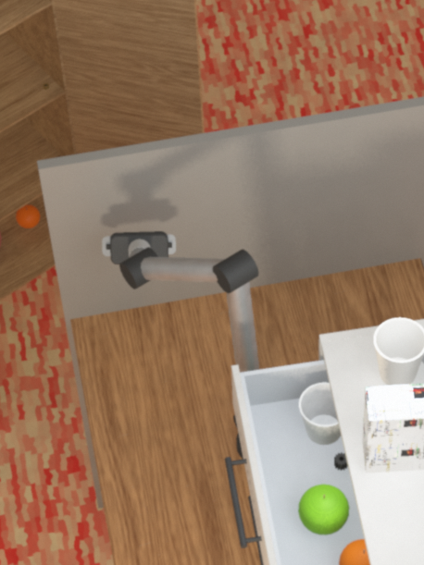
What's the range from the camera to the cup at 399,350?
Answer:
approximately 3.1 m
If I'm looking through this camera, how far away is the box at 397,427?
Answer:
approximately 2.88 m
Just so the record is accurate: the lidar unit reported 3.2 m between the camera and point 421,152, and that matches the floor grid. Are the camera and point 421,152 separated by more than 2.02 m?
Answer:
yes
